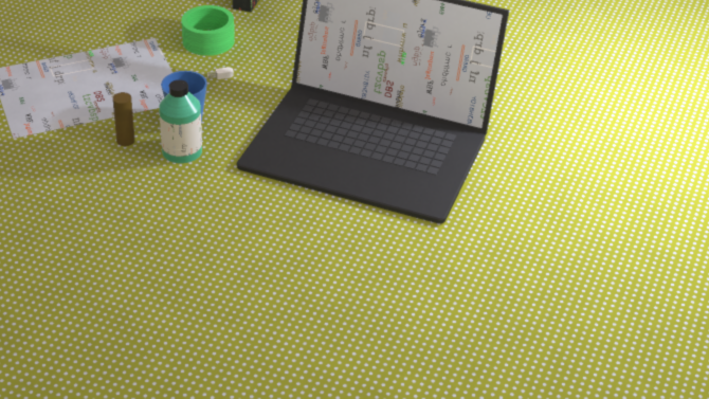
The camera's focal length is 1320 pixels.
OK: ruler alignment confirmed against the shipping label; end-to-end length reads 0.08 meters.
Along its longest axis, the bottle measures 0.14 meters.
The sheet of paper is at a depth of 2.3 meters.
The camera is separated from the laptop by 2.24 meters.
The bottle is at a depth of 2.09 meters.
